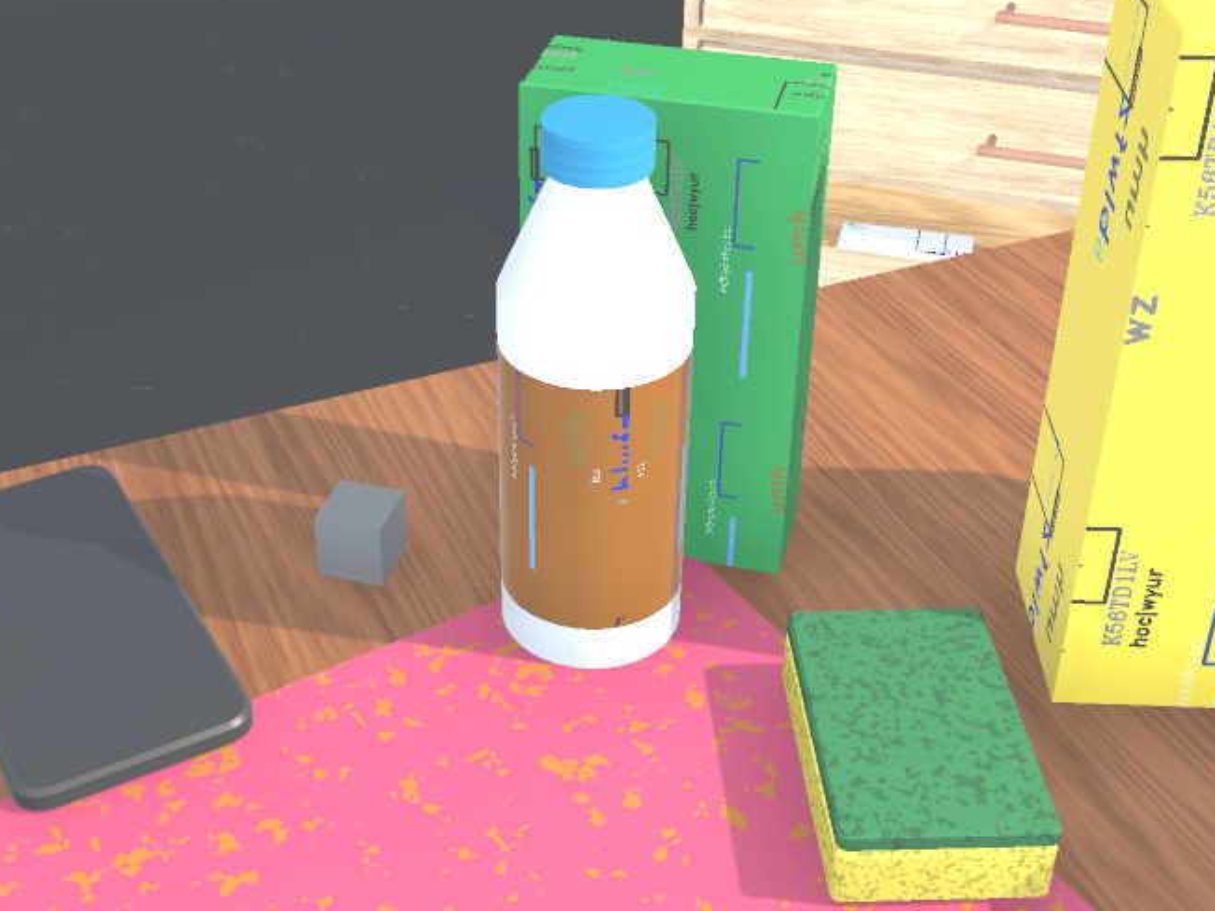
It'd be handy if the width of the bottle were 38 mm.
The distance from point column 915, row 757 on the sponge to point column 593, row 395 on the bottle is 125 mm.
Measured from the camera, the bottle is 477 mm away.
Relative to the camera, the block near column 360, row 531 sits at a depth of 554 mm.
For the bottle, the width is 52 mm.
